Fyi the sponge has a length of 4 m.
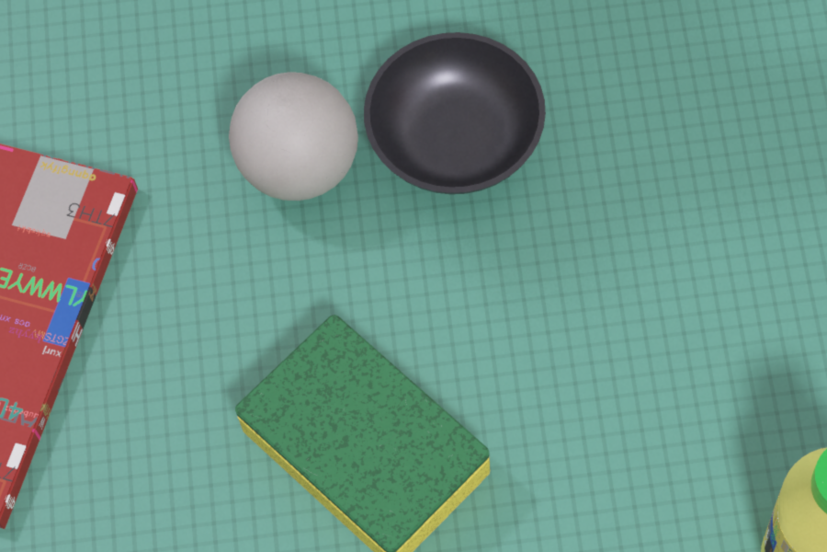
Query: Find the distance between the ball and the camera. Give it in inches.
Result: 37.3 inches
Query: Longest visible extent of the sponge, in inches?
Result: That 4 m doesn't fit this picture. I'd estimate 4 inches.
